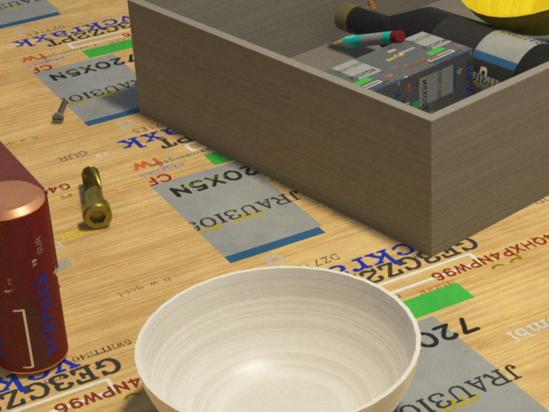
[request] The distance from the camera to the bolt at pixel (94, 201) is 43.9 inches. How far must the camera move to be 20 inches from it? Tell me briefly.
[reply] Going by the figure you gave, it's 23.9 inches.
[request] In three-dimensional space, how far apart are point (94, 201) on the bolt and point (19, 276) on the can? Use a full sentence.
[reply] The Euclidean distance from point (94, 201) on the bolt to point (19, 276) on the can measures 8.5 inches.
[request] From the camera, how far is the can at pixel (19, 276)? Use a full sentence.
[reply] Seen from the camera, the can at pixel (19, 276) lies at a depth of 35.6 inches.
